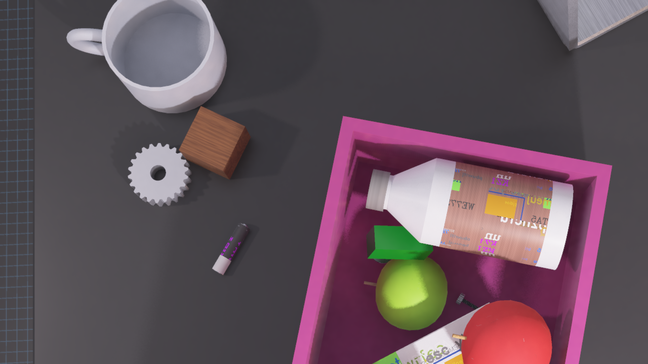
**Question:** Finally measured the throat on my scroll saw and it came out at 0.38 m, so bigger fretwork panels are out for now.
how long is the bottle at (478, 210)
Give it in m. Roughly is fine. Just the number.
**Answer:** 0.15

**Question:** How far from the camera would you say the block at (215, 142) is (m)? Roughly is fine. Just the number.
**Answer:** 1.06

